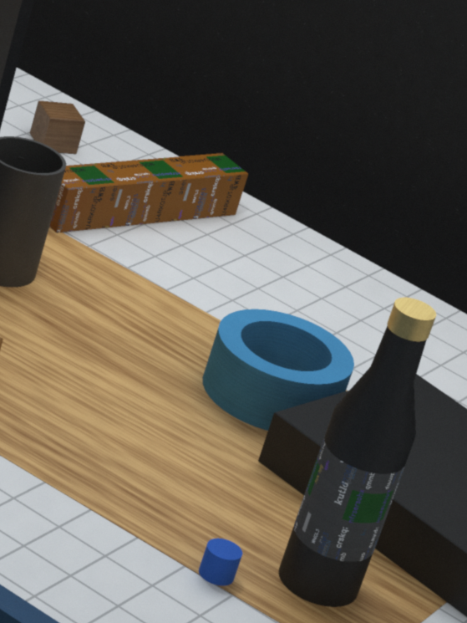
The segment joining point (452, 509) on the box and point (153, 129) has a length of 2.8 ft.
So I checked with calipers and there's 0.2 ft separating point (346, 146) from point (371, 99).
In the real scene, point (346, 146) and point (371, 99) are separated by 0.2 ft, point to point.
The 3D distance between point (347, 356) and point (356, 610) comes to 1 ft.
